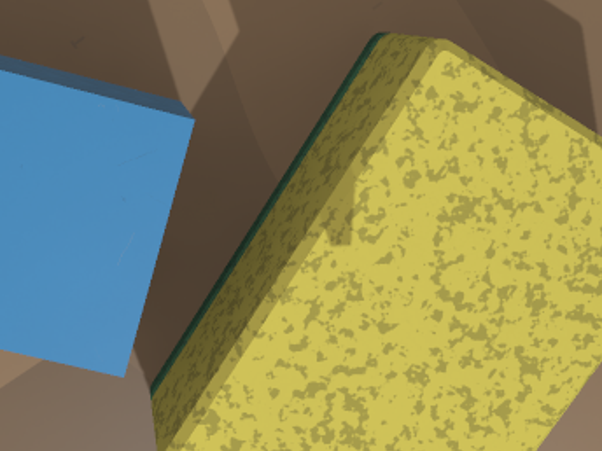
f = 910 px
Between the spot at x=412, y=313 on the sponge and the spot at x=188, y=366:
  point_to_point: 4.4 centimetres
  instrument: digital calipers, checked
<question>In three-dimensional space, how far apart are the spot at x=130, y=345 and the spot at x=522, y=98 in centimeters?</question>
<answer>7.8 centimetres</answer>
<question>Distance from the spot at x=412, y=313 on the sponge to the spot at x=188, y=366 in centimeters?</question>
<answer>It comes to 4.4 centimetres.</answer>
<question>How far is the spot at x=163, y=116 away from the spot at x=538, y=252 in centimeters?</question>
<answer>It comes to 6.7 centimetres.</answer>
